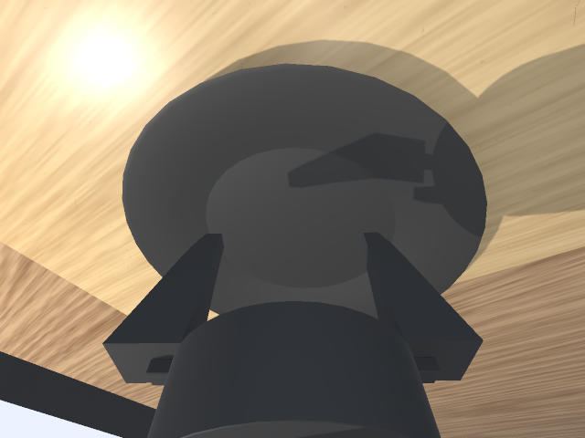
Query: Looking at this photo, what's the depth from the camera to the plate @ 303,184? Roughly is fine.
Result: 0.21 metres
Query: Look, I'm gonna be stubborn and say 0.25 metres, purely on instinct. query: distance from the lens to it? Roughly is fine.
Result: 0.21 metres
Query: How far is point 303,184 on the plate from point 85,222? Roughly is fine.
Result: 0.18 metres
